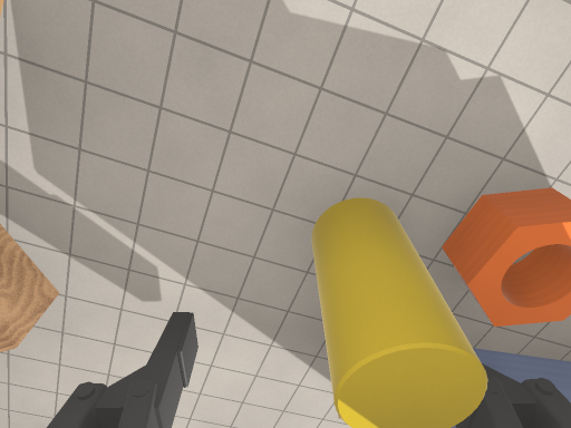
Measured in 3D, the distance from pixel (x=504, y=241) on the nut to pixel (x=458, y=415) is 5.1 cm.
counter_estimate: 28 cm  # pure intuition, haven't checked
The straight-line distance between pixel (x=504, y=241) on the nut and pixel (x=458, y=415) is 5.1 cm.
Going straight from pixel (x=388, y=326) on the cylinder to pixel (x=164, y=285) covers 9.1 cm.
